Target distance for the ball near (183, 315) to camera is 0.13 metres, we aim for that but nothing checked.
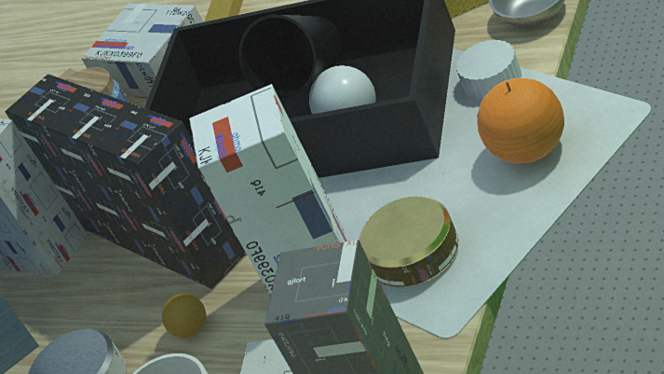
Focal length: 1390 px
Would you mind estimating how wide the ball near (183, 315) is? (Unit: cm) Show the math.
Depth ~ 124.7 cm
Edge pixels: (162, 316), (205, 316)
Apparent size = 205 - 162 = 43 px
Actual size = depth * apparent size / focal length = 124.7 * 43 / 1390 = 3.9 cm
